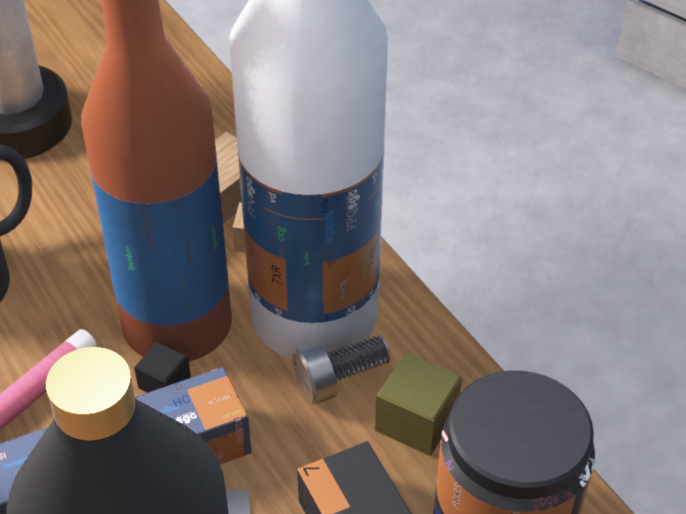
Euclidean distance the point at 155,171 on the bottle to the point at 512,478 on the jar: 261 millimetres
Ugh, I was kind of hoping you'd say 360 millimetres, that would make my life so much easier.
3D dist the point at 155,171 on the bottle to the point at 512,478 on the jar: 261 millimetres
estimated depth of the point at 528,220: 2053 millimetres
